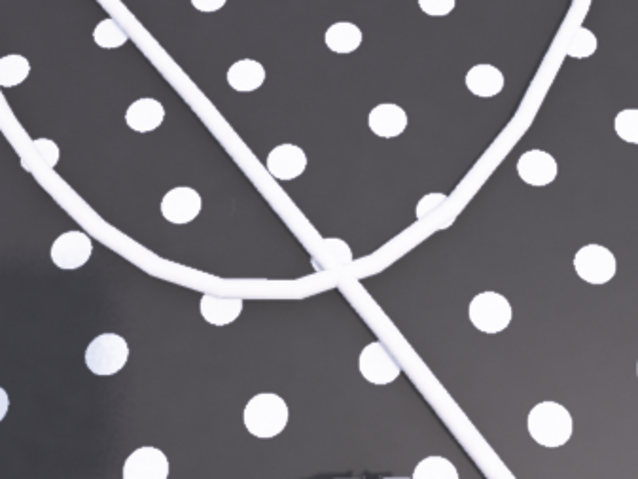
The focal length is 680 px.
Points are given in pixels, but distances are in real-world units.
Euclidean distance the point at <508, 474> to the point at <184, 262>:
0.074 metres.
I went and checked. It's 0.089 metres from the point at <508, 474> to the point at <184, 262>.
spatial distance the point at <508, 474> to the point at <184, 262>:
0.089 metres.
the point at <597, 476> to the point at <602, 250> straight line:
0.052 metres.
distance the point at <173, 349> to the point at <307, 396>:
0.033 metres.
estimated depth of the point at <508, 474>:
0.138 metres.
